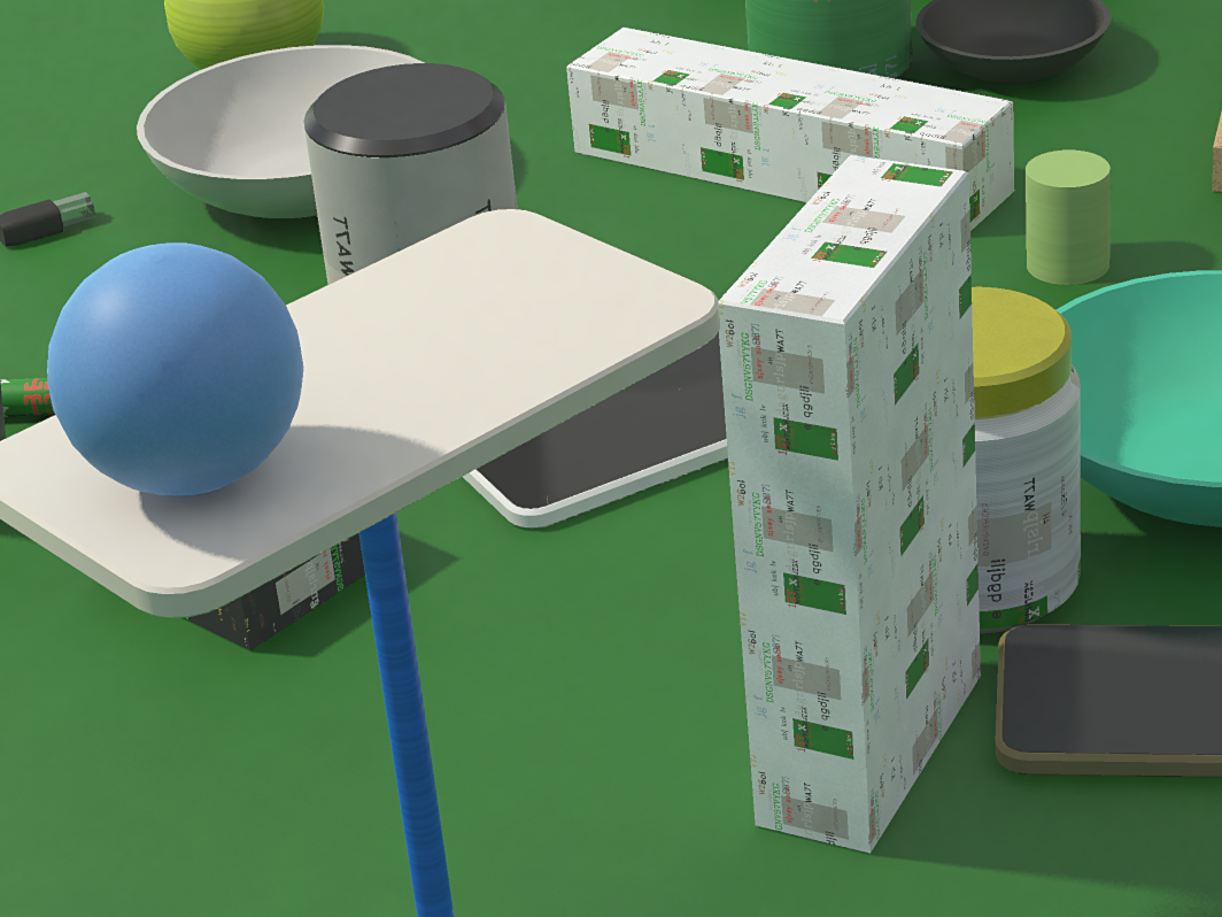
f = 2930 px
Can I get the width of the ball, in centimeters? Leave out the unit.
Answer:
5.5
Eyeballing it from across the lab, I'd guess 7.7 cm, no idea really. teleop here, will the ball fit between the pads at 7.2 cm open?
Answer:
Yes.
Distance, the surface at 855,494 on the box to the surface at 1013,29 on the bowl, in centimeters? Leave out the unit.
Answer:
59.2
